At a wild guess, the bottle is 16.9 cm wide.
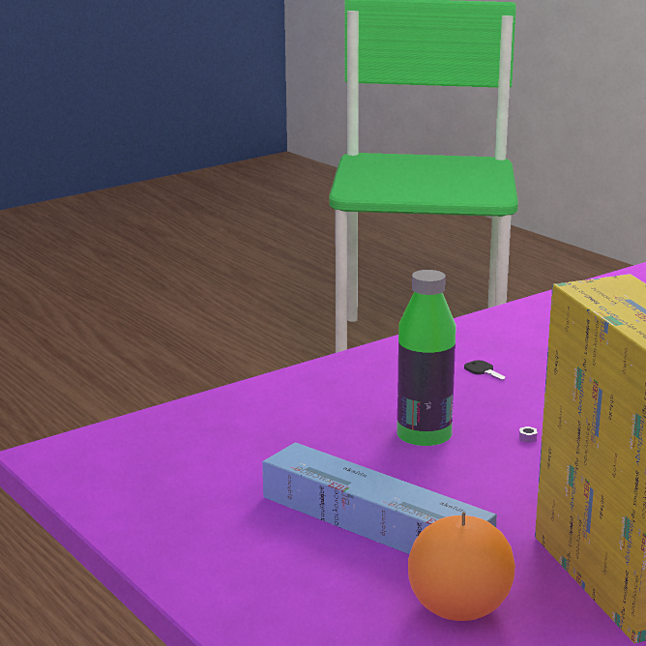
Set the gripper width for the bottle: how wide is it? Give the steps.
Depth ≈ 119.7 cm
Endpoints: (399, 357), (454, 358)
Size in the image = √((454 − 399)² + (358 − 357)²) = 55 px
Focal length ≈ 1310 px
True size = depth × size in the image / focal length = 119.7 × 55 / 1310 = 5.0 cm
